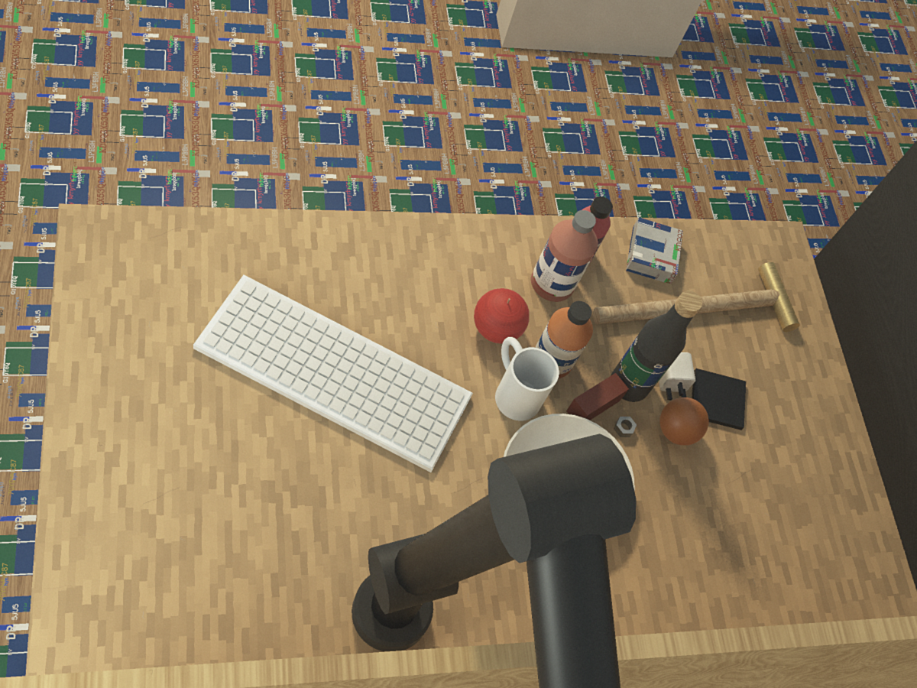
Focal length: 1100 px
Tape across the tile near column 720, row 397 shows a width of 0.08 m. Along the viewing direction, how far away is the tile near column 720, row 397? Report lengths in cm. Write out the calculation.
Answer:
True span = 8.0 cm (given)
Endpoints: (692, 392), (744, 405)
Apparent span = sqrt((744 - 692)**2 + (405 - 392)**2) = 54 px
Distance from the camera = focal length * true span / apparent span = 1100 * 8.0 / 54 = 163.0 cm
